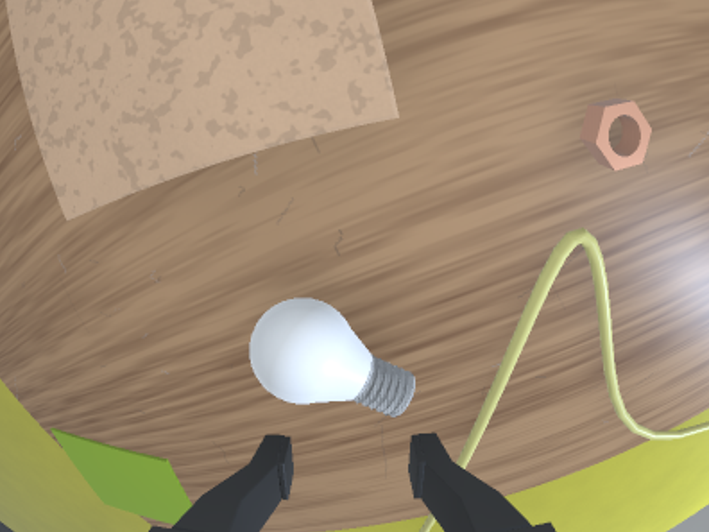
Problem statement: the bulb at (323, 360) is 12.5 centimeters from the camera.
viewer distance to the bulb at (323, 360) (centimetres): 12.5
